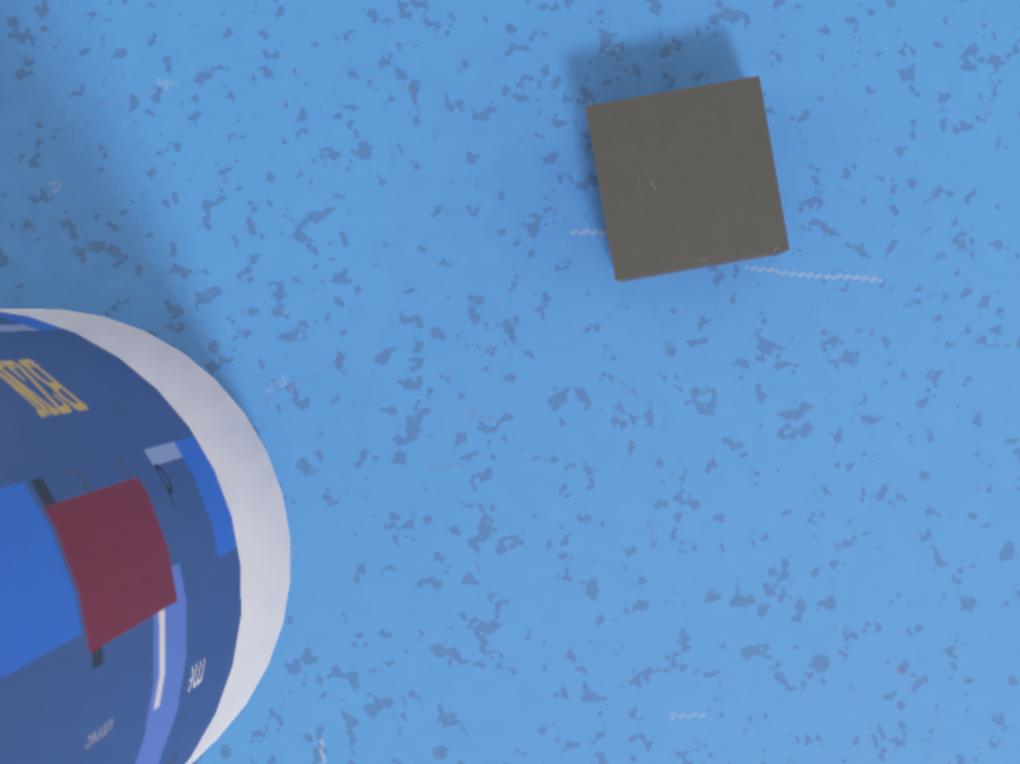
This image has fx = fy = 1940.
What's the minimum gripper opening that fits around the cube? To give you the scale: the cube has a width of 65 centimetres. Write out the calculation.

65 centimetres can't be right, so I'll go by the picture.
Distance from the camera ≈ 31.1 cm
Edges: (601, 194), (774, 164)
Span in the image = √((774 - 601)² + (194 - 164)²) = 176 px
Actual span = distance from the camera × span in the image / focal length = 31.1 × 176 / 1940 = 2.8 cm
